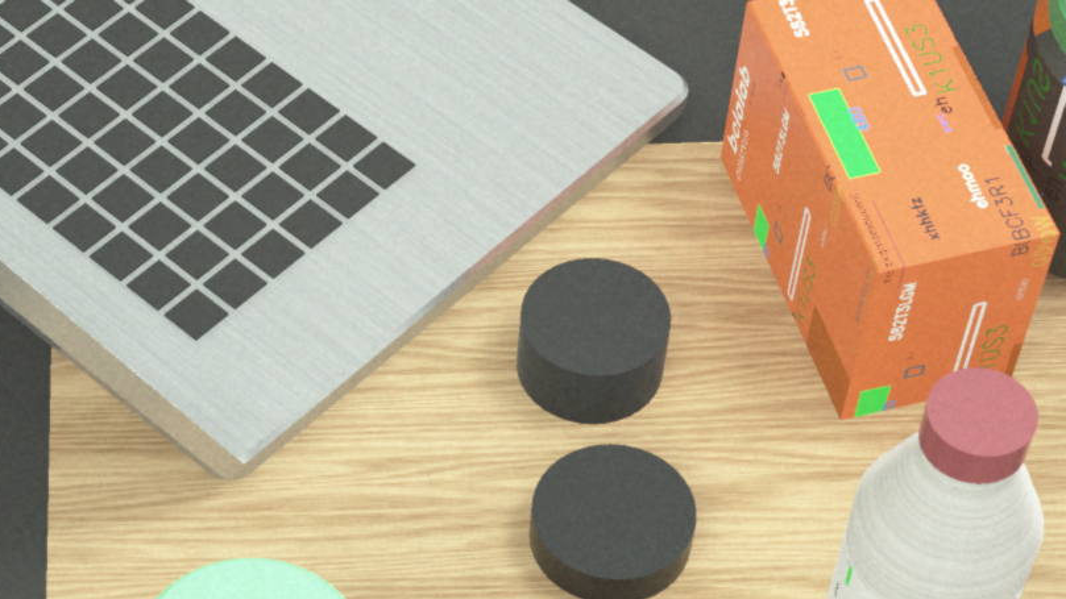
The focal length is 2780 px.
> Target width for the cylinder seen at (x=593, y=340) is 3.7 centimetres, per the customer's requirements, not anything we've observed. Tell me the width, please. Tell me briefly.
The true width of the cylinder seen at (x=593, y=340) is 4.9 centimetres.
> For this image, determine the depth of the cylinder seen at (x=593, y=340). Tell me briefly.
The cylinder seen at (x=593, y=340) has a depth from the camera of 94.2 centimetres.
